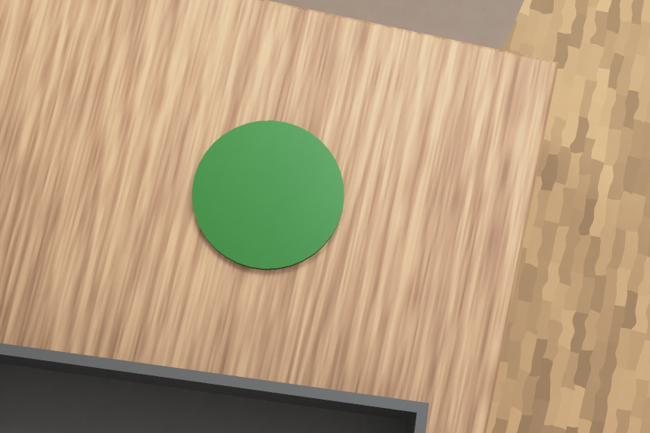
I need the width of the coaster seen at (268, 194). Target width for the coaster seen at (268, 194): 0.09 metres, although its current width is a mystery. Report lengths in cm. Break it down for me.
Depth ≈ 79.0 cm
Edges: (192, 195), (343, 195)
Size in pixels = 343 − 192 = 151 px
Focal length ≈ 1300 px
Real size = depth × size in pixels ÷ focal length = 79.0 × 151 ÷ 1300 = 9.2 cm
